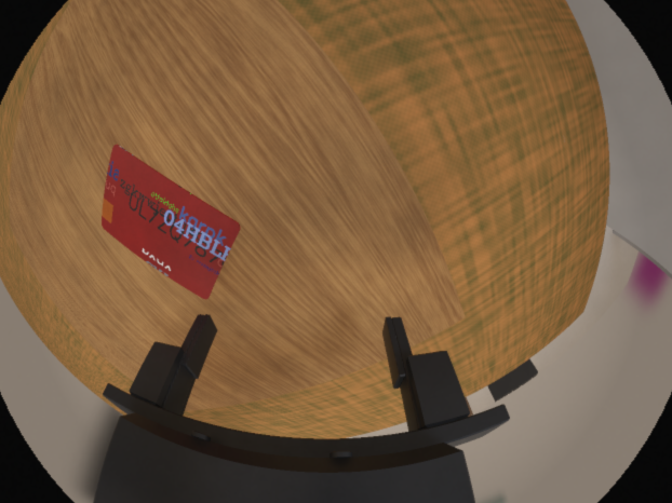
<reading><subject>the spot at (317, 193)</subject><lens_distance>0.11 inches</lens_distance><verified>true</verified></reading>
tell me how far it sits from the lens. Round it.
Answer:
0.11 inches can't be right. It looks like about 3 inches.
